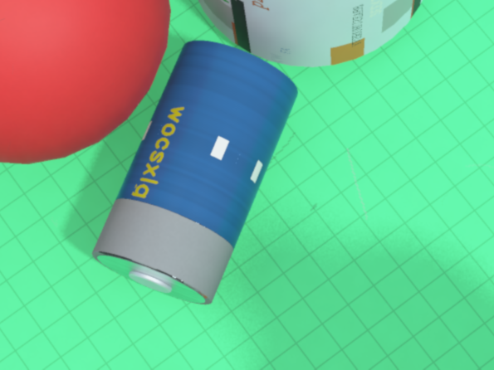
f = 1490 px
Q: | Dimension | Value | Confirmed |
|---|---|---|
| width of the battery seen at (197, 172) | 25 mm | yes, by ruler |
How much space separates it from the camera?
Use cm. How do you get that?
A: Actual span = 2.5 cm (given)
Endpoints: (140, 145), (256, 195)
Apparent span = √((256 - 140)² + (195 - 145)²) = 126 px
Distance = focal length × actual span / apparent span = 1490 × 2.5 / 126 = 29.6 cm
